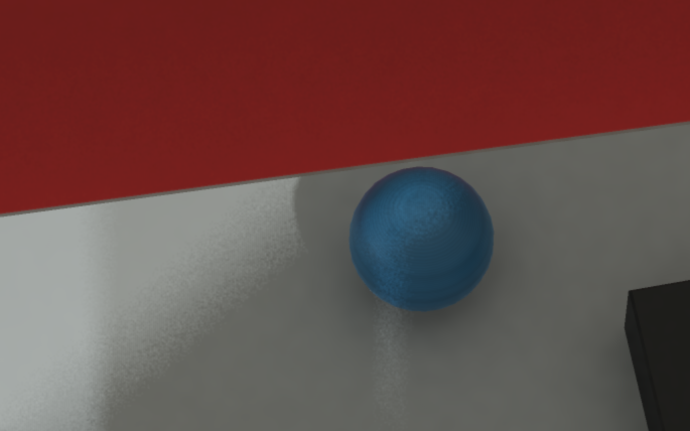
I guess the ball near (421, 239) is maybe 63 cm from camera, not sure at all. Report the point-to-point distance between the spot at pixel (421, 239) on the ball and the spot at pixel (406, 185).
Roughly 1.7 cm in a straight line.
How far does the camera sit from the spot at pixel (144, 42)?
Close to 188.7 cm.
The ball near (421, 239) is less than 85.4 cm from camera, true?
No
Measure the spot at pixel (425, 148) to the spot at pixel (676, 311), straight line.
About 75 cm.
